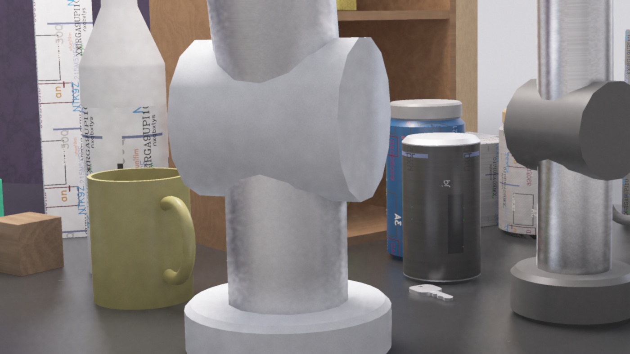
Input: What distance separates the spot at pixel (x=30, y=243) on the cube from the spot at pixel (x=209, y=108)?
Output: 36.5 cm
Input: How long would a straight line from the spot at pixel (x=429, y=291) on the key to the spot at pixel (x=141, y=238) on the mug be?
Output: 23.3 cm
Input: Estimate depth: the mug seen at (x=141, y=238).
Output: 82.3 cm
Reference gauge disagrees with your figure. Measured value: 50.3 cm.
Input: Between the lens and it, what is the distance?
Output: 50.3 cm
